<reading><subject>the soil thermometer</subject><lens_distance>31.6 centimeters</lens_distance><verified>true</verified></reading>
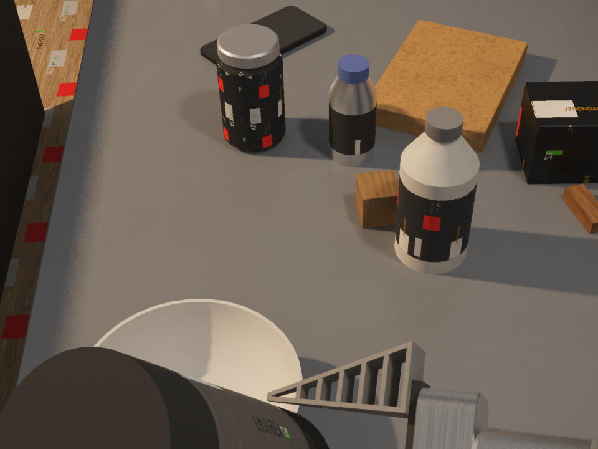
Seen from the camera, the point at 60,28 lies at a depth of 224 centimeters.
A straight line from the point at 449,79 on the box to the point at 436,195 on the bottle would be 27.6 centimeters long.
